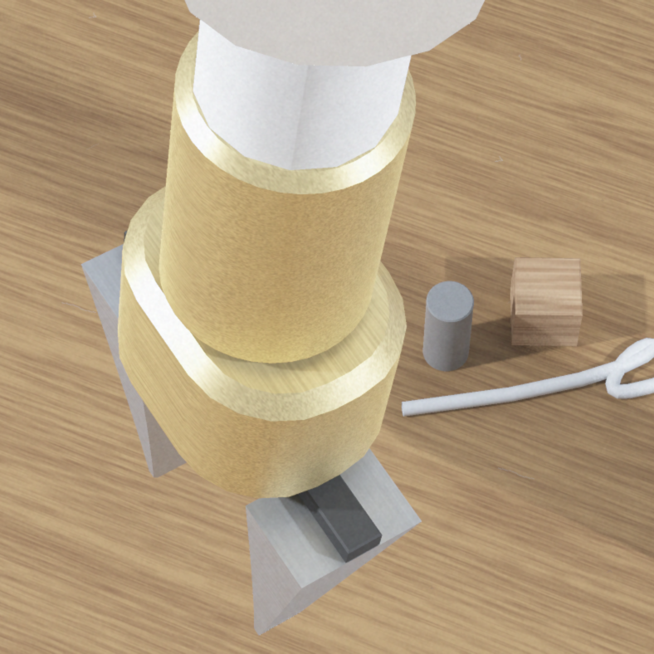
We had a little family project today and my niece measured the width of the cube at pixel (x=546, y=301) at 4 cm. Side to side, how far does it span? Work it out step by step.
Real span = 4.0 cm (your figure)
There's nothing to calculate: the width is 4.0 cm.
